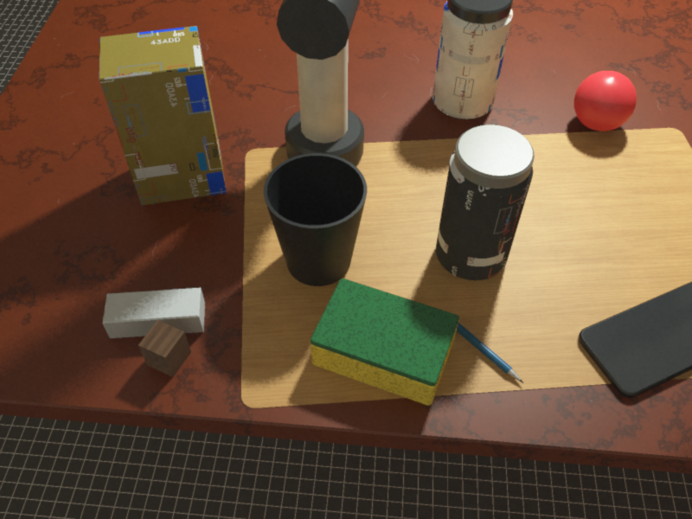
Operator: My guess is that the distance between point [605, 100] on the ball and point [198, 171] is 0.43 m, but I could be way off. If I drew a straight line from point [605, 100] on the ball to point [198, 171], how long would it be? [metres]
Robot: about 0.444 m
